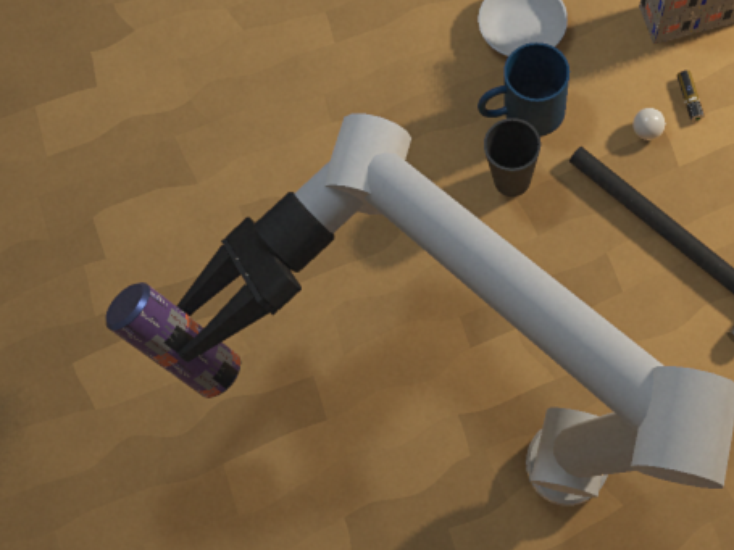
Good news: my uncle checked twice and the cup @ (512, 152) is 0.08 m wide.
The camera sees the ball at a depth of 1.66 m.
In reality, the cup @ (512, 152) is 0.08 m wide.
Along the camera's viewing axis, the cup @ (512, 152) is 1.65 m out.
